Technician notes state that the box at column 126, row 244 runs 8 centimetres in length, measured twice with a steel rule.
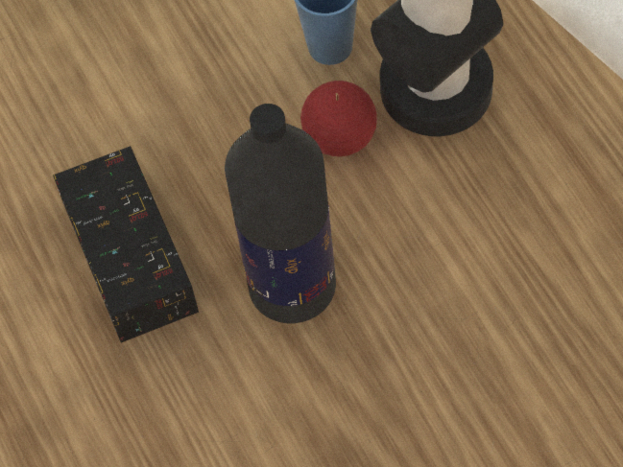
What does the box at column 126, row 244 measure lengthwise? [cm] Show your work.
Actual span ≈ 8.0 cm (from the question)
Answer: 8.0 cm
